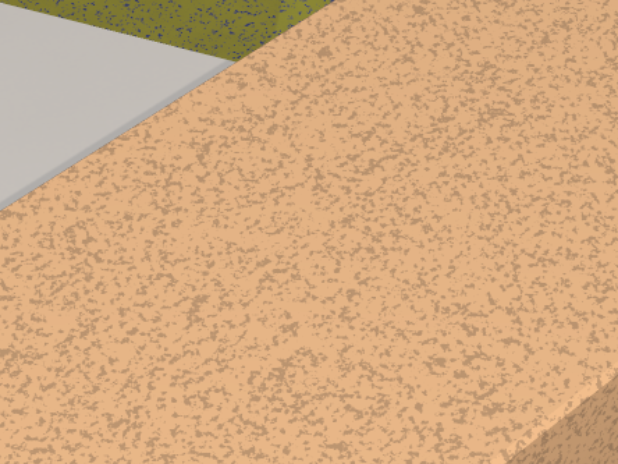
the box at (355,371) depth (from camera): 0.249 meters
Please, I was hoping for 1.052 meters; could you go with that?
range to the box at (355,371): 0.249 meters
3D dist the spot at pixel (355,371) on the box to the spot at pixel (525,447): 0.02 meters
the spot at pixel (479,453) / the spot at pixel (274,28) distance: 1.449 meters
